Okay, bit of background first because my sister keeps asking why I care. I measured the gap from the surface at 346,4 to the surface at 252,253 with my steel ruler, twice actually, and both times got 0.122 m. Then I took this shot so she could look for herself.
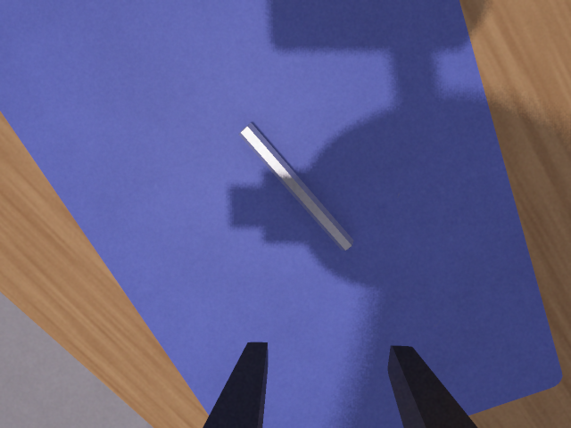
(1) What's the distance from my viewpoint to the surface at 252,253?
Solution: 0.188 m
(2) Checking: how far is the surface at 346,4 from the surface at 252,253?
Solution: 0.122 m
